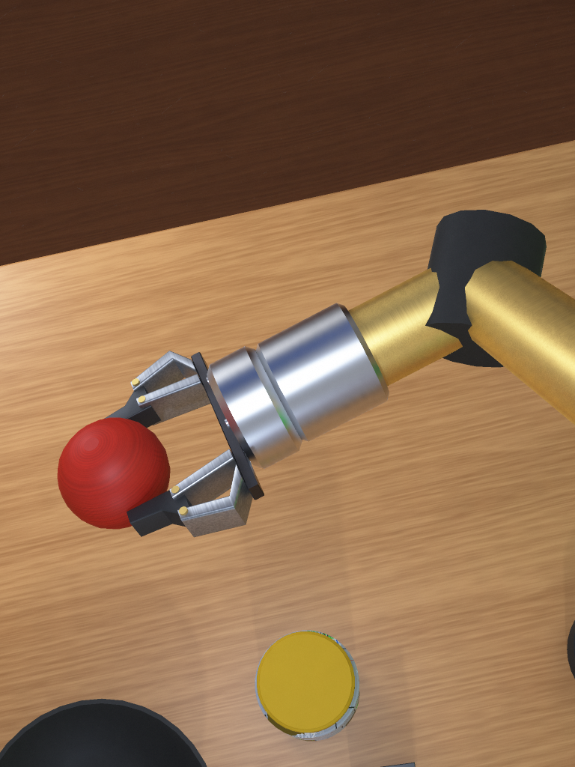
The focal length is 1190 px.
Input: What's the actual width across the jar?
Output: approximately 0.067 m
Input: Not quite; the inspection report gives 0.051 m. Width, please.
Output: 0.051 m
